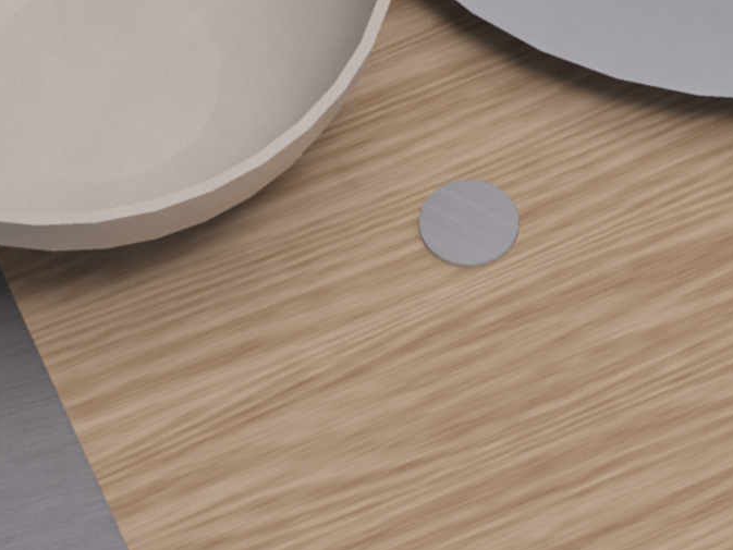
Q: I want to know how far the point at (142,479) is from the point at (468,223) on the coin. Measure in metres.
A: 0.105 m.
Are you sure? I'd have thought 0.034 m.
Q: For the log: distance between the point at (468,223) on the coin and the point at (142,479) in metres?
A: 0.105 m.
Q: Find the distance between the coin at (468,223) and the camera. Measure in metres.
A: 0.723 m.
